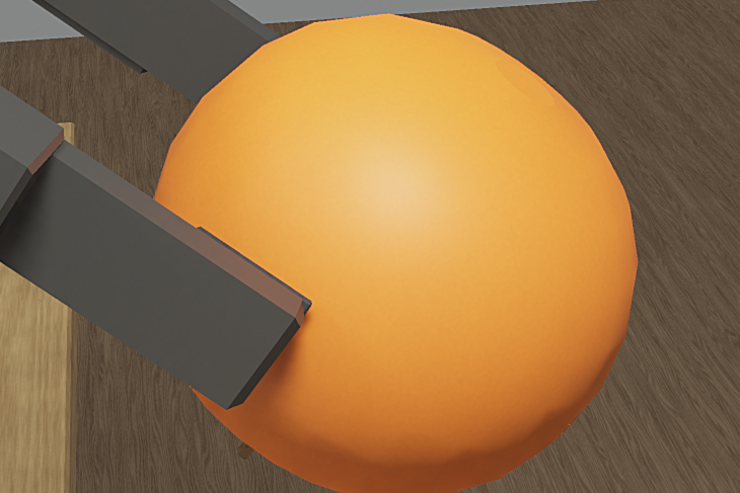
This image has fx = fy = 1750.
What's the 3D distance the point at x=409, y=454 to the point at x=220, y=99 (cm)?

Approx. 6.3 cm.

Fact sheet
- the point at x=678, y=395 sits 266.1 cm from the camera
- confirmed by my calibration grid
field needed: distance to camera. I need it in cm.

266.1 cm.

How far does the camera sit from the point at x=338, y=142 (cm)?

Approx. 25.8 cm.

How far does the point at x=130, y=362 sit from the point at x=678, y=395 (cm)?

Approx. 87.1 cm.

